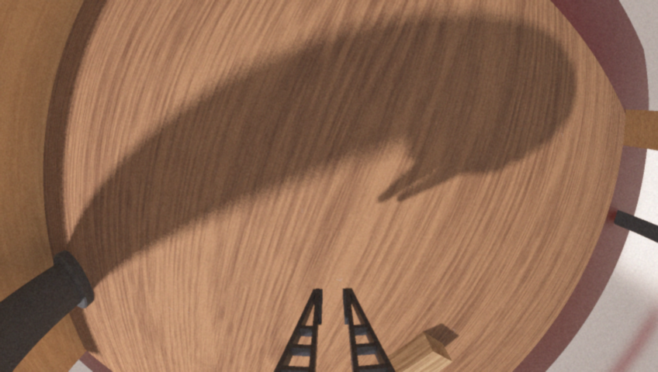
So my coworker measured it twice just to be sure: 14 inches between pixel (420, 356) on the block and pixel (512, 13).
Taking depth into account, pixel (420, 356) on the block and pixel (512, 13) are 14 inches apart.
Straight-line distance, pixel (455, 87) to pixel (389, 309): 7.9 inches.
